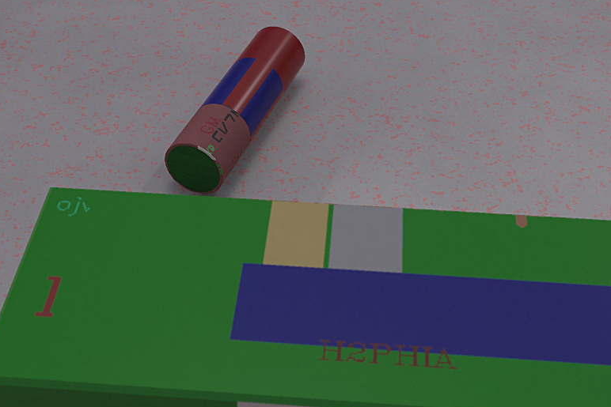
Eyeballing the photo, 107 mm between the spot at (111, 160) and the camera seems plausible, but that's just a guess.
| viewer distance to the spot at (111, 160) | 310 mm |
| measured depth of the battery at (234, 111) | 300 mm |
